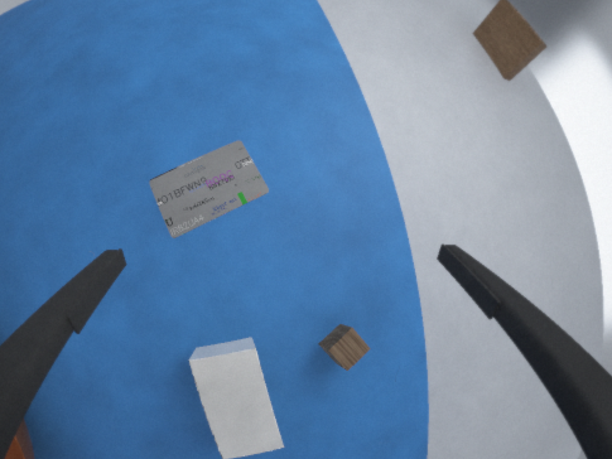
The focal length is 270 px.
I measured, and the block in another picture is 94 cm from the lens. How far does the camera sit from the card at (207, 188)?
About 19.8 cm
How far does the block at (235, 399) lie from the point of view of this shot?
About 13.9 cm
